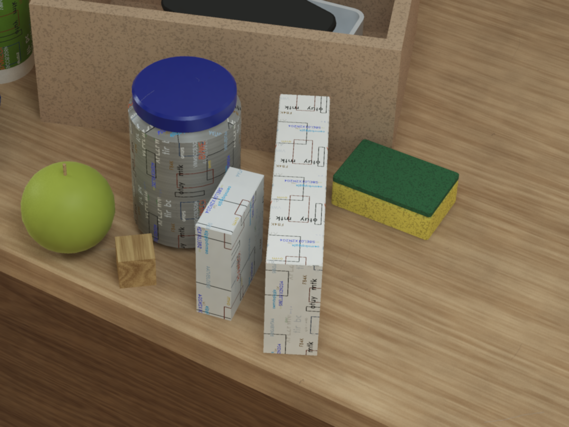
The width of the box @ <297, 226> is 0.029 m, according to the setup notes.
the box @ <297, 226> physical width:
0.029 m
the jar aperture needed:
0.063 m
